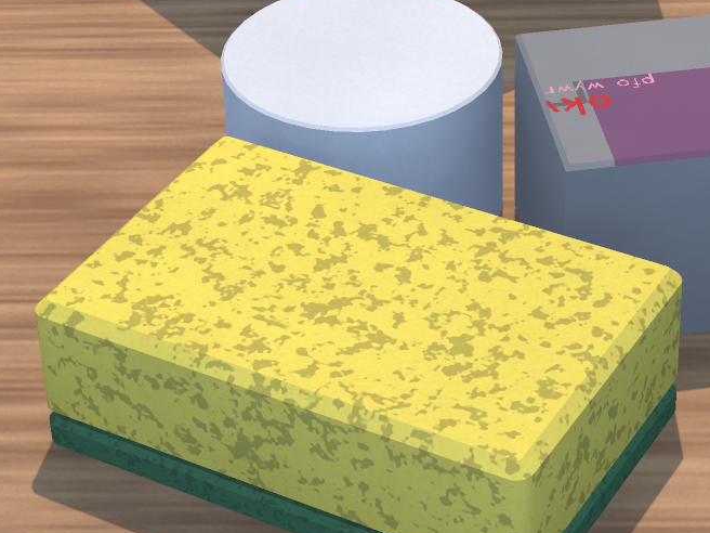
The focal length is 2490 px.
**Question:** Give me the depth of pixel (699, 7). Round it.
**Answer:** It's 51 cm away.

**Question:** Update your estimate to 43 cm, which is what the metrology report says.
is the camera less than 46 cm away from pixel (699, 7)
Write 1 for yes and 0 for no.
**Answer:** 1

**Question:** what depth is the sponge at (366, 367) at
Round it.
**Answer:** The depth is 31 cm.

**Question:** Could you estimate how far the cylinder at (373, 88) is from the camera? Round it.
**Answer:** 36 cm from the camera.

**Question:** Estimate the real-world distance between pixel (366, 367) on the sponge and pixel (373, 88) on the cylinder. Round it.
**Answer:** I get 6 cm.

